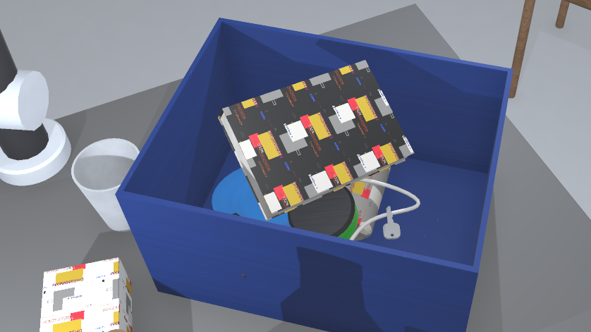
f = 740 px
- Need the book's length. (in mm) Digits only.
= 200
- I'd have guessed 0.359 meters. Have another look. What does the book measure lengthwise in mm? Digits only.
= 200
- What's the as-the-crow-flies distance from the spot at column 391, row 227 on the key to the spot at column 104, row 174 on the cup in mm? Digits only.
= 413
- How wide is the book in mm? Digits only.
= 138
